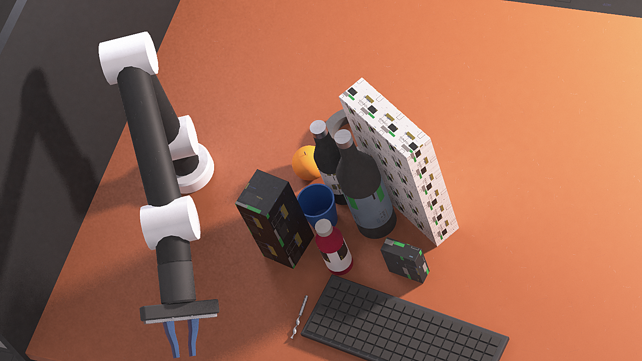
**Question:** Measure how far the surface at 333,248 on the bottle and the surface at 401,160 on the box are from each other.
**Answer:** Estimated: 0.25 m.

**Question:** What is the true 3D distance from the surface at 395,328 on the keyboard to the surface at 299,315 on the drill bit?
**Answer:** Looks like 0.19 m.

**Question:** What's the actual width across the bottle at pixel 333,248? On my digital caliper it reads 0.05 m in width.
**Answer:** 0.05 m

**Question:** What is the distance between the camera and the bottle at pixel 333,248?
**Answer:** Depth: 3.05 m.

